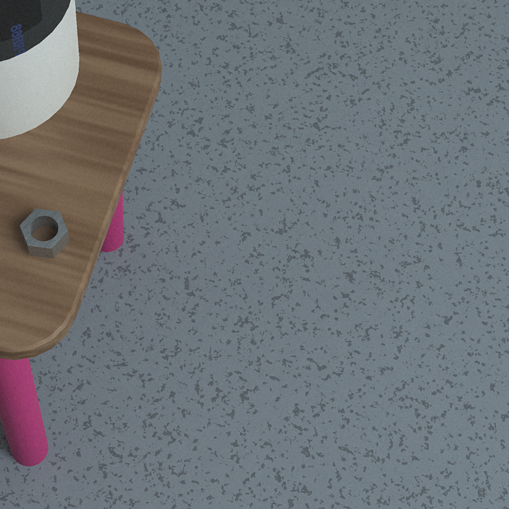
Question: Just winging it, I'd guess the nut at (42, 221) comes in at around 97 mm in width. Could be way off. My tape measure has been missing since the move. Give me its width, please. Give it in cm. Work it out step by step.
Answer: Distance from the camera ~ 35.6 cm
Endpoints: (24, 241), (65, 225)
Size in the image = sqrt((65 - 24)**2 + (241 - 225)**2) = 44 px
Focal length ~ 1190 px
Physical size = distance from the camera * size in the image / focal length = 35.6 * 44 / 1190 = 1.3 cm
